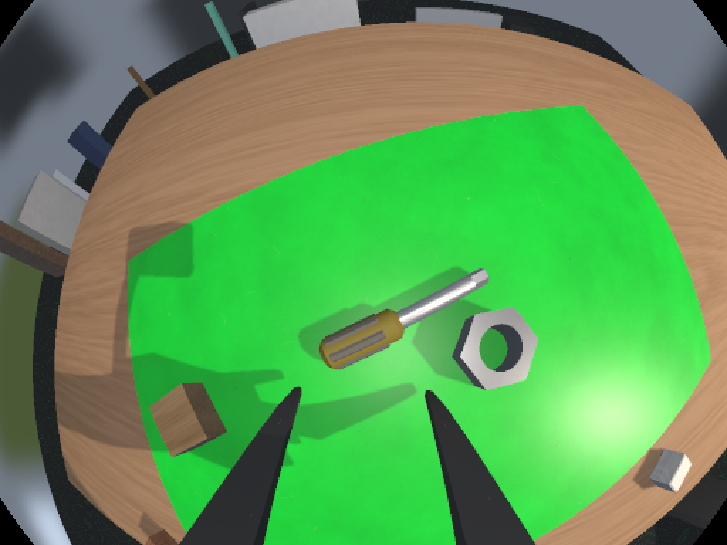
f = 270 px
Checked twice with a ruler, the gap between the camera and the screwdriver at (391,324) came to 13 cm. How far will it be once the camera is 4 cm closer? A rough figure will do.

9 cm

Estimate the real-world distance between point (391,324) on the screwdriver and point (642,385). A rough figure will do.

20 cm

